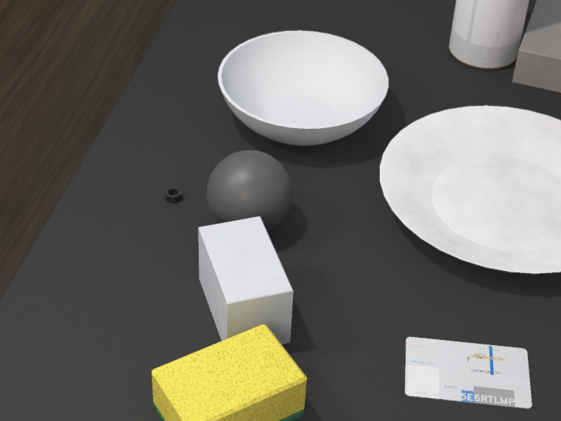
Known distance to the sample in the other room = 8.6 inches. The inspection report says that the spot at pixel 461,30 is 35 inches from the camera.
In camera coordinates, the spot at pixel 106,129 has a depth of 32.5 inches.
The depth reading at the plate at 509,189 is 31 inches.
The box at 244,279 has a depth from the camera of 25.6 inches.
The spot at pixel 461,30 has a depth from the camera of 35 inches.
